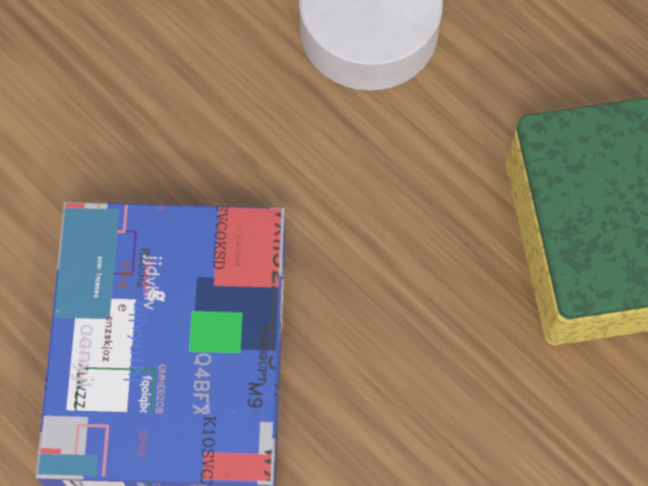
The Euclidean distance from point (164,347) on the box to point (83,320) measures 27 mm.
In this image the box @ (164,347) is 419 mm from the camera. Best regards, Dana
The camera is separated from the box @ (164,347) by 419 mm.
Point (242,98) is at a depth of 480 mm.
